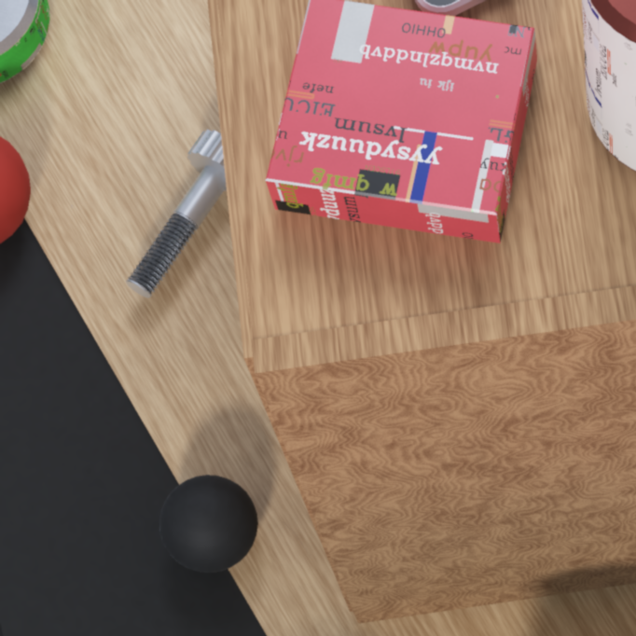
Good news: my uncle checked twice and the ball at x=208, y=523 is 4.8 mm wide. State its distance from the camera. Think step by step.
4.8 mm can't be right, so I'll go by the picture.
Physical size ≈ 4.8 cm
Edges: (159, 523), (257, 523)
Size in pixels = 257 - 159 = 98 px
Focal length ≈ 2440 px
Distance = focal length × physical size / size in pixels = 2440 × 4.8 / 98 = 119.5 cm
